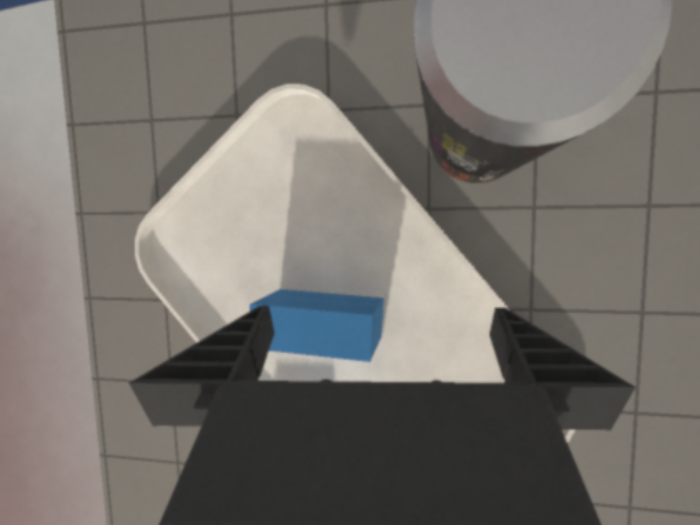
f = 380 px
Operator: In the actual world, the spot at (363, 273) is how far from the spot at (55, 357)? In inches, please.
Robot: Approximately 9.2 inches.
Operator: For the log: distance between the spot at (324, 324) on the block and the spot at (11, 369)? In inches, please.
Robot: approx 10.3 inches
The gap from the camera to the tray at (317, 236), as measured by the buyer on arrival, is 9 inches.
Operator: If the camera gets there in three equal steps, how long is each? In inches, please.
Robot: That would be 3 inches.
